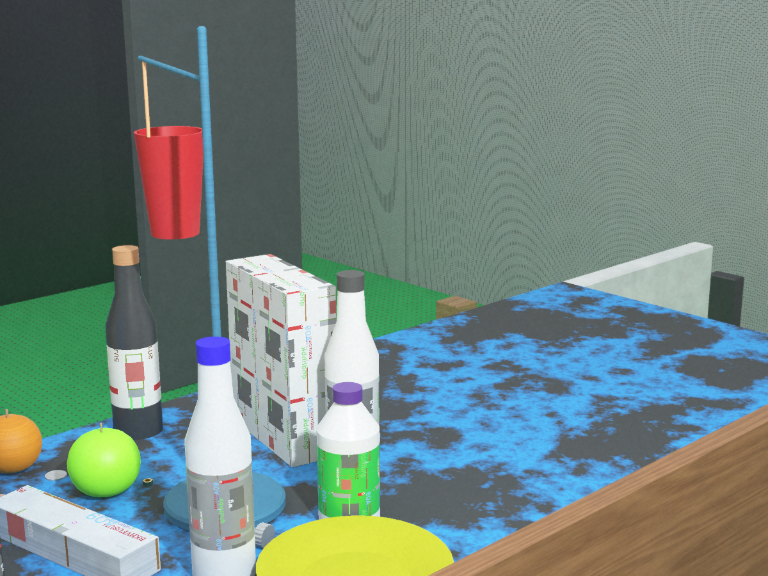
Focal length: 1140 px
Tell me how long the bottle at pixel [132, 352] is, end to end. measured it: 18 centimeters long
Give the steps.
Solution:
True size = 18.0 cm (your figure)
Answer: 18.0 cm
